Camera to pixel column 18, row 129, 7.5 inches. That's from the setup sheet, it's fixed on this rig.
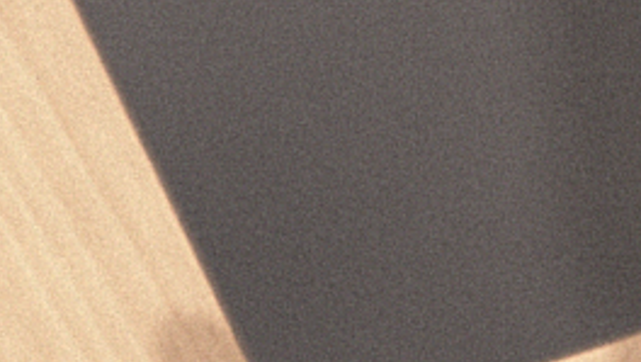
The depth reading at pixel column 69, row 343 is 8 inches.
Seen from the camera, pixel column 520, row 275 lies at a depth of 3.9 inches.
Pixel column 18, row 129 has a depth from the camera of 7.5 inches.
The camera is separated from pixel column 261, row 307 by 4 inches.
